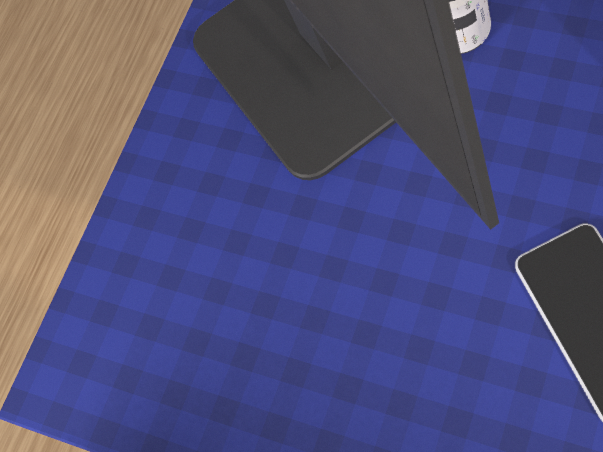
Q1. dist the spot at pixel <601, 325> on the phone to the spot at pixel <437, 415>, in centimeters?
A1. Around 15 cm

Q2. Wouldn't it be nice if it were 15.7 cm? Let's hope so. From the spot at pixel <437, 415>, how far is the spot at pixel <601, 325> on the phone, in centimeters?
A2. Around 15 cm

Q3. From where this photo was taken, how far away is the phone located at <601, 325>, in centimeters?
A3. Around 79.9 cm

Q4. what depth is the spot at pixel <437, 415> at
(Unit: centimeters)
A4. Around 81.7 cm

